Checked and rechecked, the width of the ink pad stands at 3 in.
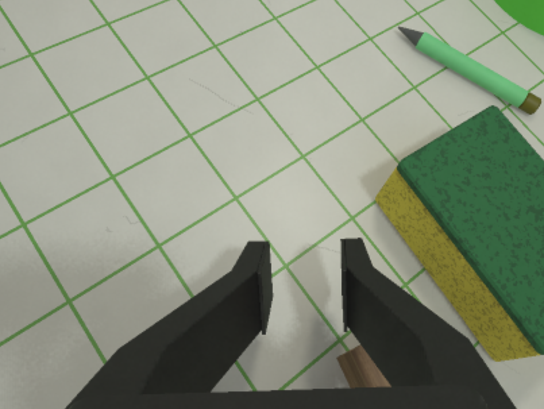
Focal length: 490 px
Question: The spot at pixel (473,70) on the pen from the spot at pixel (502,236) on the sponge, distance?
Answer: about 4.2 in

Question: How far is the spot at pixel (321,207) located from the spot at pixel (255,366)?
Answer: about 2.8 in

